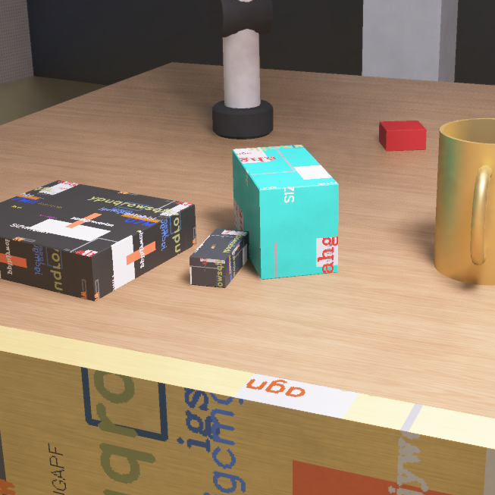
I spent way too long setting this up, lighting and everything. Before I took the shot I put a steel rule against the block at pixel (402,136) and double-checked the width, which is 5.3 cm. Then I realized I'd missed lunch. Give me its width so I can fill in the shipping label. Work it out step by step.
Real size = 5.3 cm (from the question)
Answer: 5.3 cm
